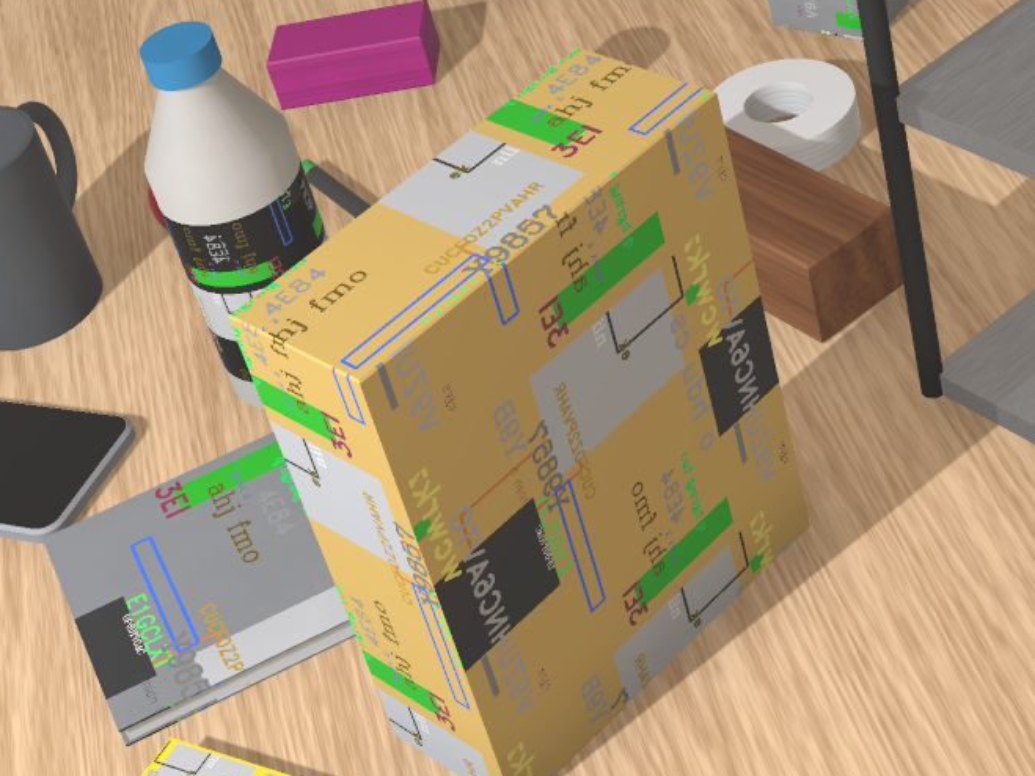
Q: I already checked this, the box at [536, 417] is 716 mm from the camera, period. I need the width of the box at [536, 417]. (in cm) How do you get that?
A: Depth = 71.6 cm (as stated)
Edges: (338, 590), (754, 270)
Apparent size = √((754 - 338)² + (590 - 270)²) = 525 px
Focal length ≈ 2280 px
Actual size = depth · apparent size / focal length = 71.6 · 525 / 2280 = 16.5 cm
